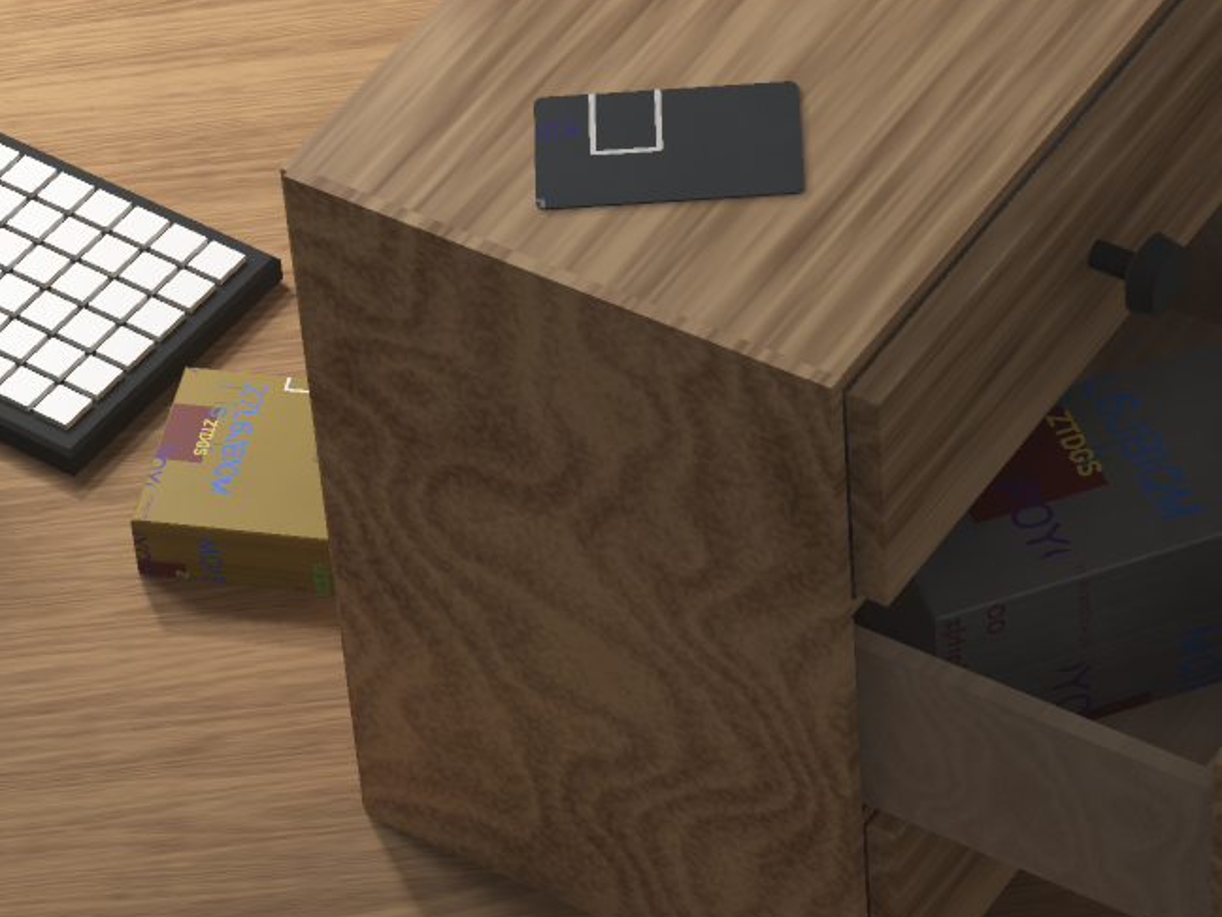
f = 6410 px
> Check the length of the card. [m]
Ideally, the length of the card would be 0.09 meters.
0.08
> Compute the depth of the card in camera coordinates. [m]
2.07
